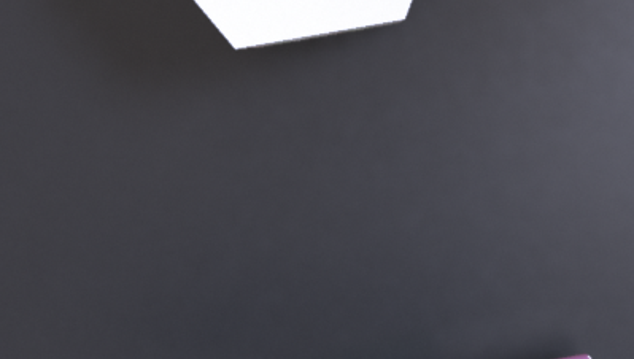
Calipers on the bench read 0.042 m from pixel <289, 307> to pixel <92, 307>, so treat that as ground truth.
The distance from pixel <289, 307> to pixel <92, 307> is 0.042 m.
